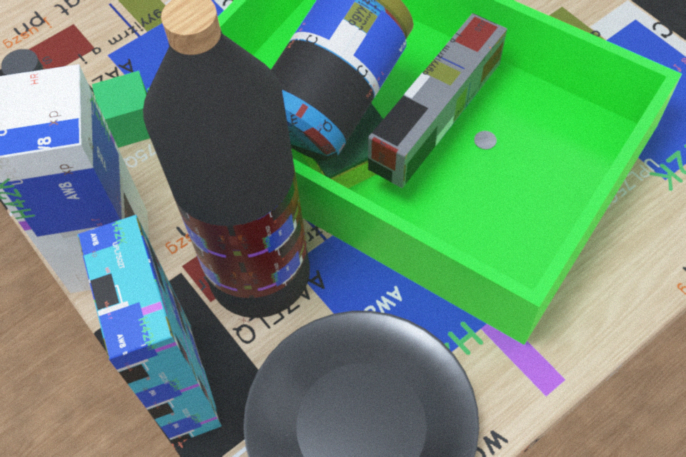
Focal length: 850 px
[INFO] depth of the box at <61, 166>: 0.58 m
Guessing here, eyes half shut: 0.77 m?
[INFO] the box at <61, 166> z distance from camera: 0.58 m
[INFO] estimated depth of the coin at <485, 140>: 0.79 m
